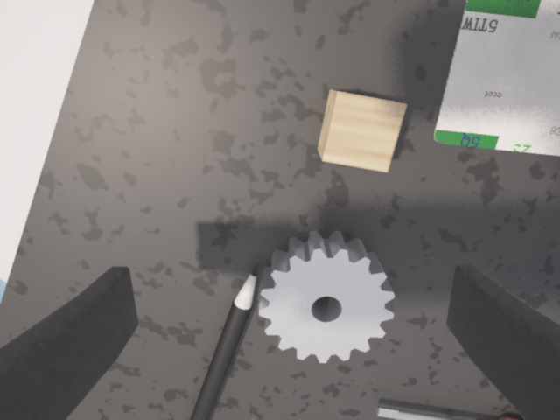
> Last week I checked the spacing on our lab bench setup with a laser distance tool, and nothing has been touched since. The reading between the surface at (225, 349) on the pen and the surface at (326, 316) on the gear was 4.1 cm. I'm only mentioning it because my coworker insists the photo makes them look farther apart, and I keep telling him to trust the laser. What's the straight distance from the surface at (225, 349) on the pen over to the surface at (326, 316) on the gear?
4.1 cm
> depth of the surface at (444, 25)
10.2 cm
